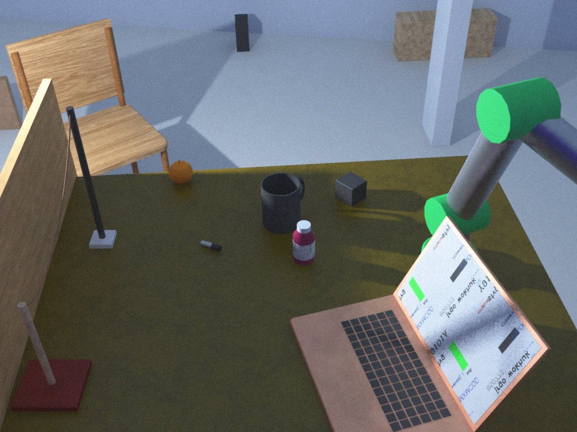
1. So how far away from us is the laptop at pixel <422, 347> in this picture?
around 1.301 m
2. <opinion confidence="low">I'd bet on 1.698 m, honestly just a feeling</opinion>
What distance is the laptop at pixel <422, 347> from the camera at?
around 1.301 m
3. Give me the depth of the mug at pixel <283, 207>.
around 1.536 m
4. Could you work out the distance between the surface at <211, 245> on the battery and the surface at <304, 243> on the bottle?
around 0.226 m
